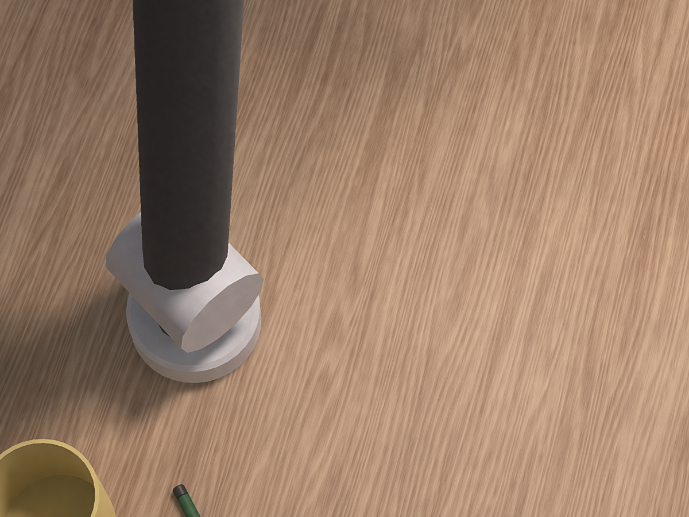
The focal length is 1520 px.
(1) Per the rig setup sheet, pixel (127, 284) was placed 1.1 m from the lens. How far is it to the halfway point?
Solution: That comes to 0.55 m.
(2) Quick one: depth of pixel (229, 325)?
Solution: 1.13 m from the camera.
